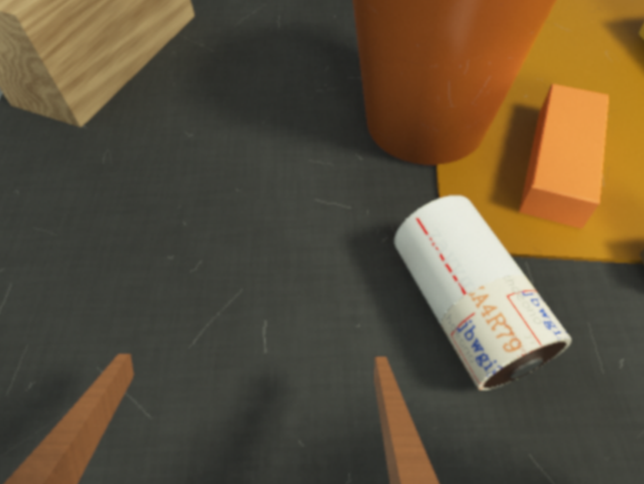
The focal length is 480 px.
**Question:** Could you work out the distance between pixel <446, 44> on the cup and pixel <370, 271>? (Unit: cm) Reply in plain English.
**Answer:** Just about 9.1 cm.

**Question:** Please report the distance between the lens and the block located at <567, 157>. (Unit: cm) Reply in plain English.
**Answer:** Around 20.4 cm.

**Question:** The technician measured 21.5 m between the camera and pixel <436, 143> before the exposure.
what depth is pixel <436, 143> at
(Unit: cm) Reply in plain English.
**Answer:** That 21.5 m doesn't fit this picture. I'd estimate 21.5 cm.

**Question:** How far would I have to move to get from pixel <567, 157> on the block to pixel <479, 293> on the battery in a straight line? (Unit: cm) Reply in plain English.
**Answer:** Looks like 9 cm.

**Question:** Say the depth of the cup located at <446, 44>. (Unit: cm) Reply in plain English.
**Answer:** Estimated at 16.8 cm.

